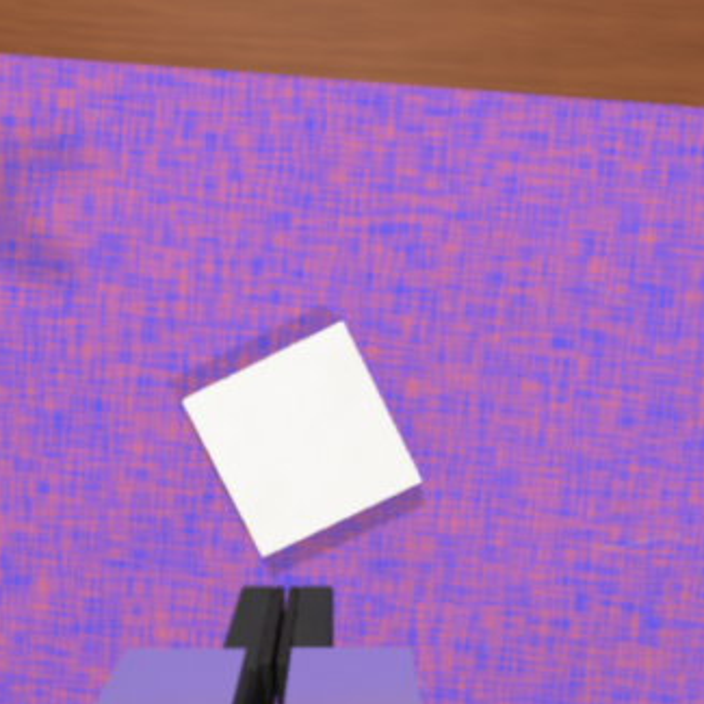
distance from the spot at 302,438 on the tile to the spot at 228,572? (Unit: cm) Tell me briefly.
Just about 5.5 cm.
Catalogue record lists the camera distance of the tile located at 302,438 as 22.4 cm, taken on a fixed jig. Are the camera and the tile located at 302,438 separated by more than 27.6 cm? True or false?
False.
